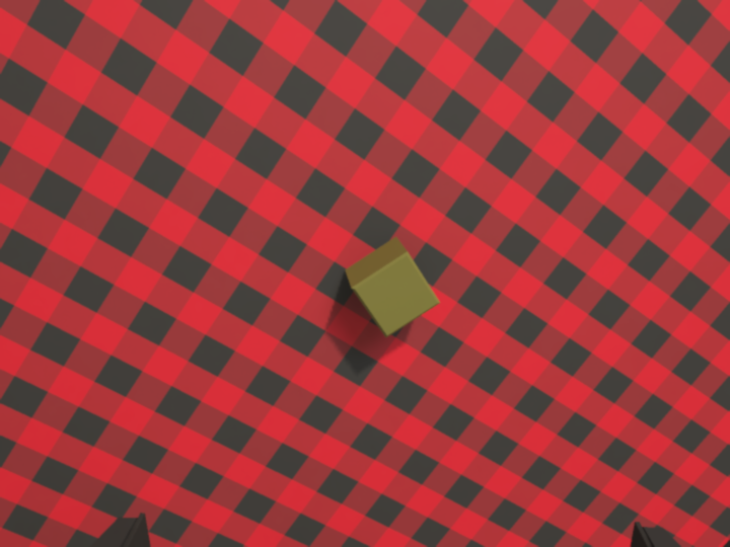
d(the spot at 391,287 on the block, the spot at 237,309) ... 5.9 cm
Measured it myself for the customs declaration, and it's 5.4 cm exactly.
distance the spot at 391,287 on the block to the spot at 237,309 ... 5.4 cm
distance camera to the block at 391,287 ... 18.9 cm
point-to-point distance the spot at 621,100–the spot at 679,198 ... 4.2 cm
